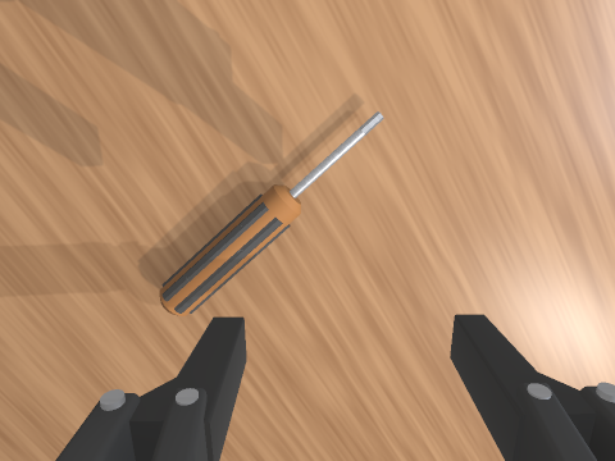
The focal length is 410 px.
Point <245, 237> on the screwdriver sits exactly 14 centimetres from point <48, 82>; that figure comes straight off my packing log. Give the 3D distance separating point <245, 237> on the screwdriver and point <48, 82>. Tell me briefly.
Using the given value, 14 centimetres.
